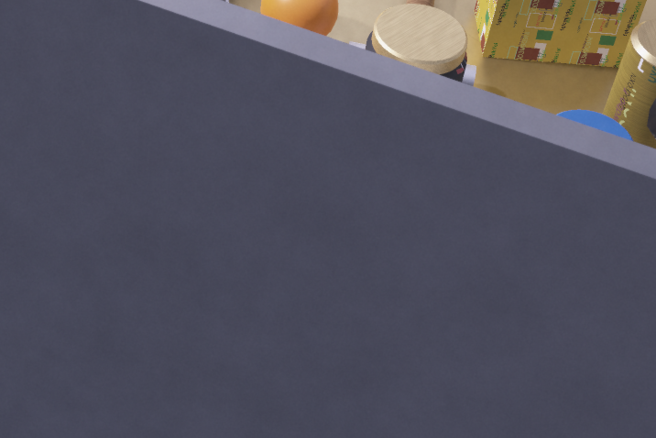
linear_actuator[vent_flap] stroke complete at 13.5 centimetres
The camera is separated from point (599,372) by 72.9 centimetres.
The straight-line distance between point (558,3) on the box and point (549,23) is 2.2 centimetres.
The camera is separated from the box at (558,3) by 122 centimetres.
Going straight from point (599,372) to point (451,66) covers 42.6 centimetres.
